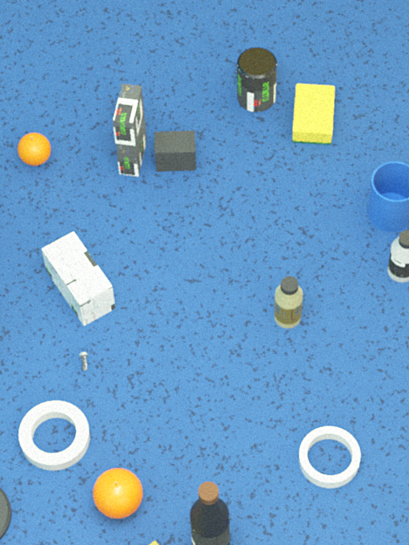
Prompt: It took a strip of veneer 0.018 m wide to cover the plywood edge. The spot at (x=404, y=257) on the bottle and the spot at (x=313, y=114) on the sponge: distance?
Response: Around 0.37 m.

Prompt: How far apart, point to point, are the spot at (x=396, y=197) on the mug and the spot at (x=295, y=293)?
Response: Roughly 0.33 m in a straight line.

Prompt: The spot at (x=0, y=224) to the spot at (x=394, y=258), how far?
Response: Somewhere around 0.71 m.

